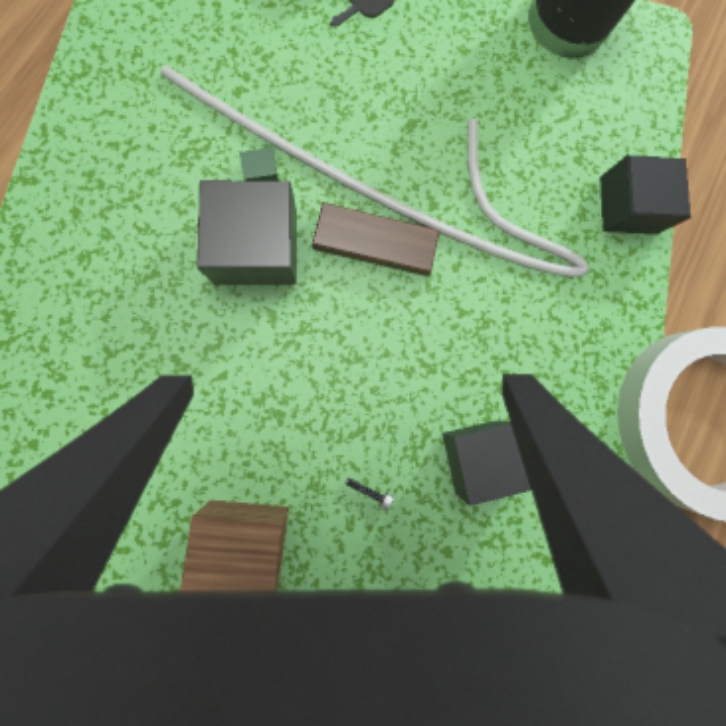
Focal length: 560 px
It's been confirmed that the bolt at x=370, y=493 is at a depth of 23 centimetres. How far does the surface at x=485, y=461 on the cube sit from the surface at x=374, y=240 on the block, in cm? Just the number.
9.8
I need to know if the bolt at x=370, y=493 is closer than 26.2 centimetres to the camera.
yes
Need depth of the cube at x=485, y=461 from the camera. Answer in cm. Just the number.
21.2
